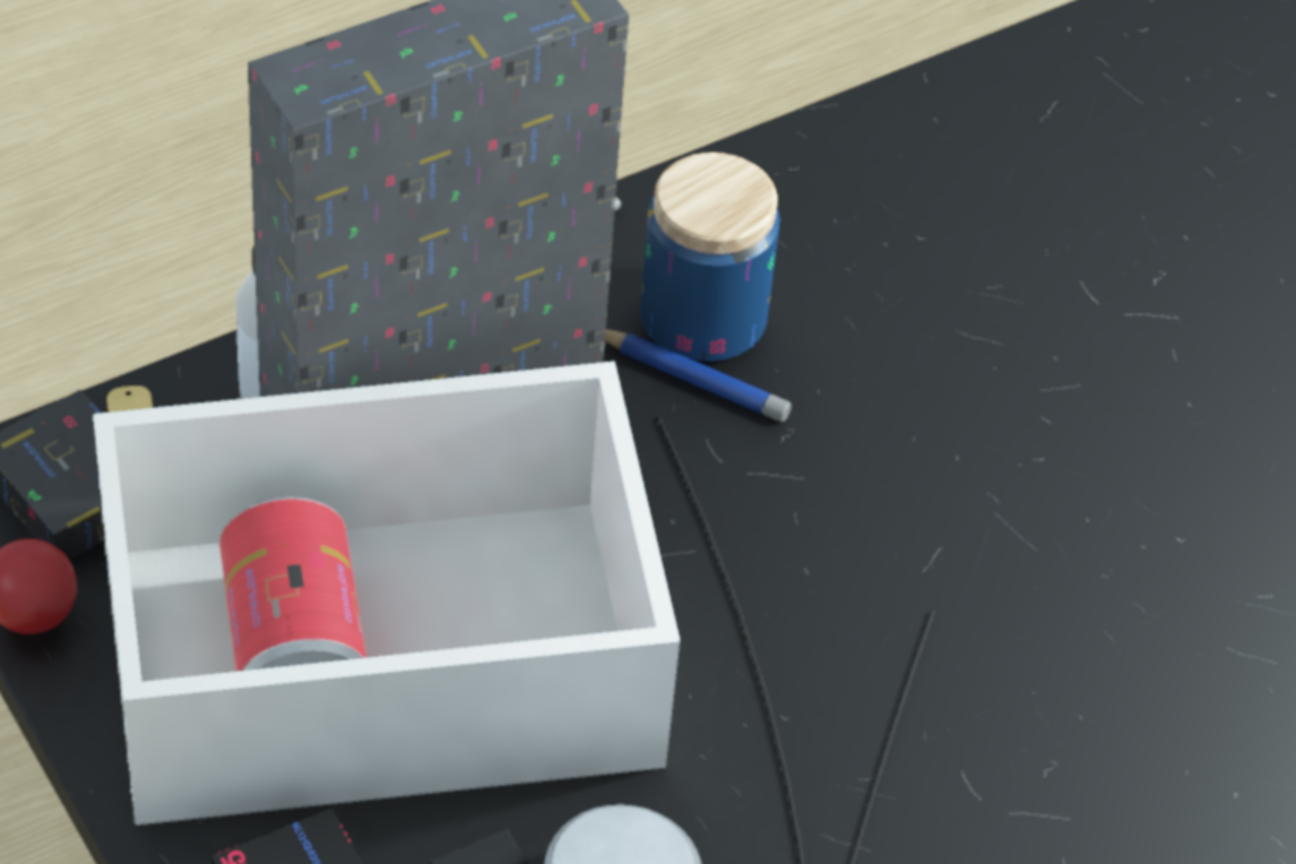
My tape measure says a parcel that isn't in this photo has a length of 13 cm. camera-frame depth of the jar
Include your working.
Actual size ≈ 12.9 cm
Opposite edges: (700, 360), (719, 153)
Apparent size = sqrt((719 - 700)^2 + (360 - 153)^2) = 208 px
Focal length ≈ 3550 px
Depth = focal length * actual size / apparent size = 3550 * 12.9 / 208 = 220.2 cm
